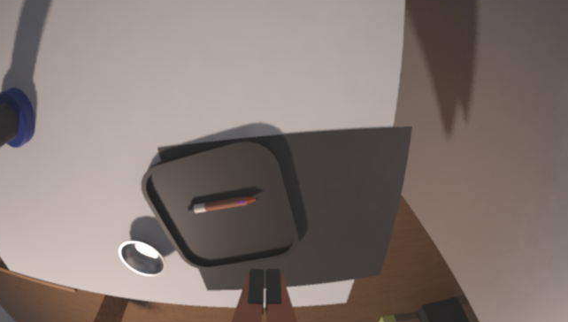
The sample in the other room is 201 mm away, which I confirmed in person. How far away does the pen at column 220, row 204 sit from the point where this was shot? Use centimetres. Maybe 32.1 centimeters.
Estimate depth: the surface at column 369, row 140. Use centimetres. Roughly 30.9 centimeters.
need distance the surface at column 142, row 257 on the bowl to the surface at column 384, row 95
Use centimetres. Roughly 42.6 centimeters in a straight line.
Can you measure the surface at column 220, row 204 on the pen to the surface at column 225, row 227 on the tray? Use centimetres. Around 4.8 centimeters.
